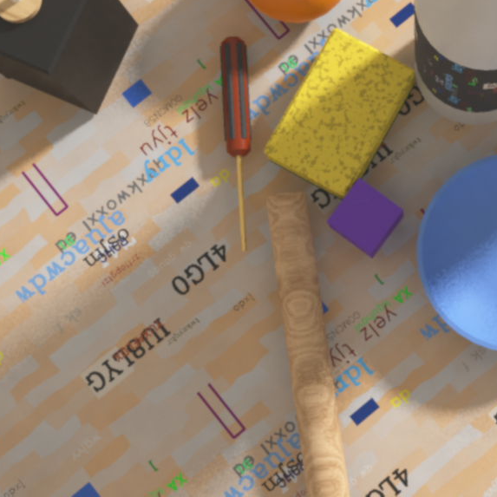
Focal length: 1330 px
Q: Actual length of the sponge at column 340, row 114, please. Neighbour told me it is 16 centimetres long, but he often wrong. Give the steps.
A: Distance ≈ 81.2 cm
Endpoints: (304, 179), (377, 50)
Span in pixels = √((377 − 304)² + (179 − 50)²) = 148 px
Real span = distance × span in pixels ÷ focal length = 81.2 × 148 ÷ 1330 = 9.0 cm
